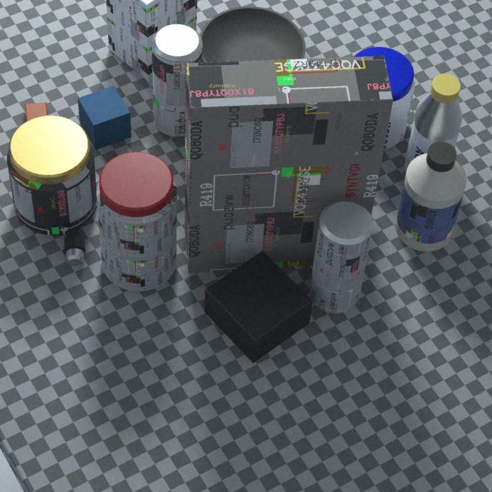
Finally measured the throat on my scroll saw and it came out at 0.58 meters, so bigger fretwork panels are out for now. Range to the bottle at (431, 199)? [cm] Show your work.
True size ≈ 6.2 cm
Endpoints: (402, 189), (460, 203)
Size in the image = sqrt((460 - 402)^2 + (203 - 189)^2) = 60 px
Focal length ≈ 1430 px
Depth = focal length * true size / size in the image = 1430 * 6.2 / 60 = 147.8 cm
